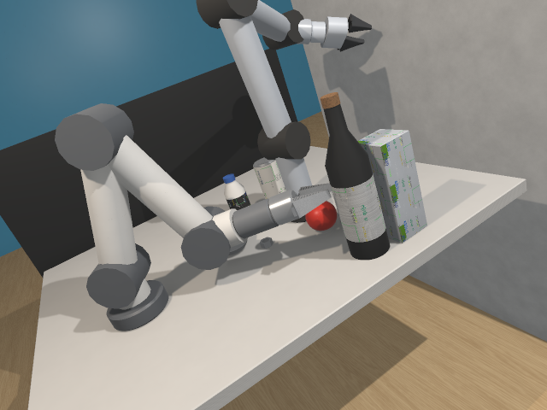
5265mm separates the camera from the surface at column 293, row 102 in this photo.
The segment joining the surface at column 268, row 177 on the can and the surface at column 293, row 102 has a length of 4262mm.
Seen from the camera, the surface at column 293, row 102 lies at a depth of 5265mm.
